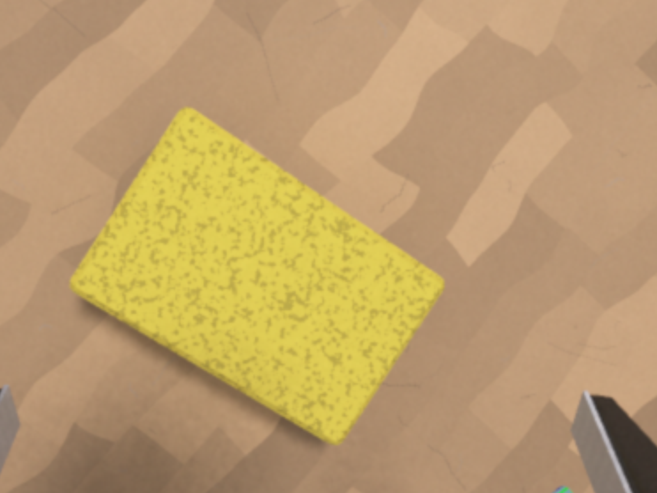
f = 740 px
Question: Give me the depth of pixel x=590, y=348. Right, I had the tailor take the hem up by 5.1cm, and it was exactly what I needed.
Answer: ~27.8cm

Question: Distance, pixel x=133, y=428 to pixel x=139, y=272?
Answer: ~6.8cm

